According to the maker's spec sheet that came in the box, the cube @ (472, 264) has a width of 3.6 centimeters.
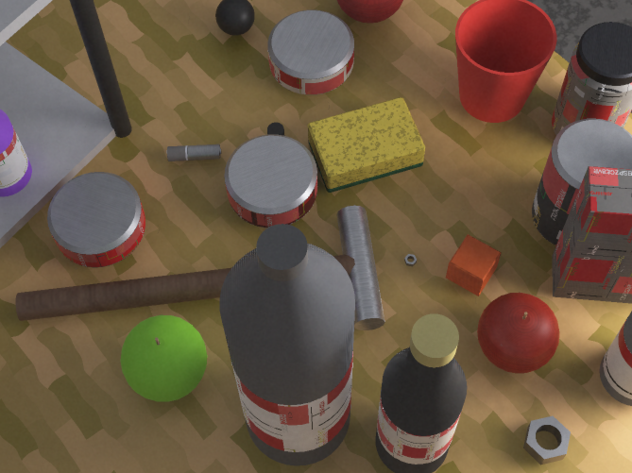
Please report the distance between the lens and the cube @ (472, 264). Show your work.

True span = 3.6 cm (as stated)
Edges: (454, 254), (491, 275)
Span in pixels = √((491 - 454)² + (275 - 254)²) = 43 px
Focal length ≈ 1060 px
Depth = focal length · true span / span in pixels = 1060 · 3.6 / 43 = 88.7 cm
